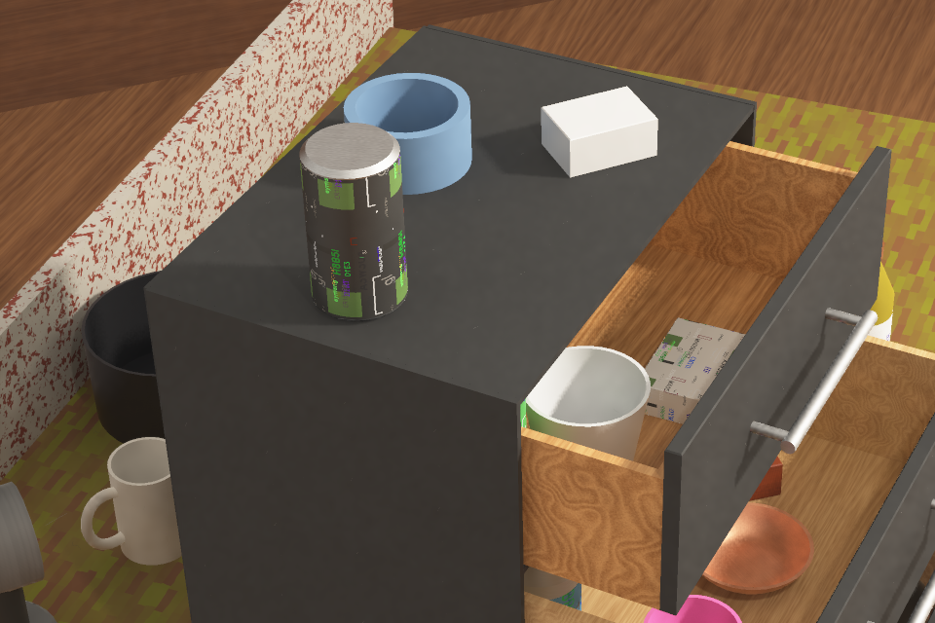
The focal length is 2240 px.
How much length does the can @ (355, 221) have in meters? 0.13 m
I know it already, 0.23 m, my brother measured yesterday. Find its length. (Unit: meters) 0.23 m
